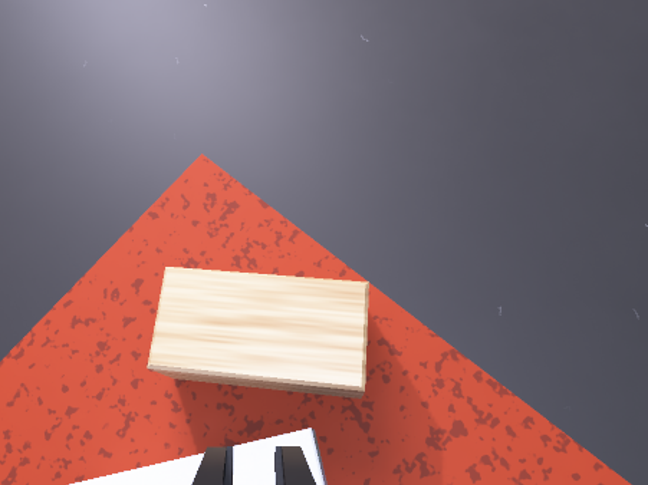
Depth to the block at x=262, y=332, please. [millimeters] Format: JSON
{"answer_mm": 210}

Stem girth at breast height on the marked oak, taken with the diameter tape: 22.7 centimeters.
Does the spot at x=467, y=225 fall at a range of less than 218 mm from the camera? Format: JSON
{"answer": false}

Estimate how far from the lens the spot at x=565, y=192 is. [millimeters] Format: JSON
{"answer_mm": 268}

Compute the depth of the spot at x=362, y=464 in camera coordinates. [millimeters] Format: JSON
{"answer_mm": 234}

